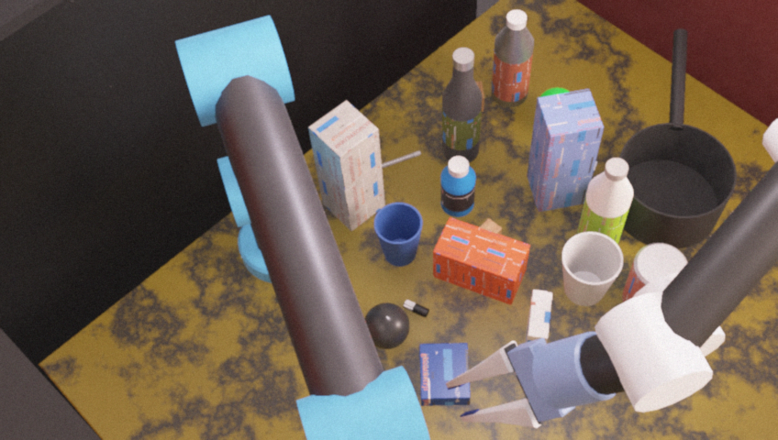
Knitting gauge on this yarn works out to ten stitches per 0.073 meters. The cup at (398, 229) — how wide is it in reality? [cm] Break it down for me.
Depth ≈ 146.9 cm
Endpoints: (377, 234), (419, 234)
Span in the image = 419 − 377 = 42 px
Focal length ≈ 980 px
Physical span = depth × span in the image / focal length = 146.9 × 42 / 980 = 6.3 cm
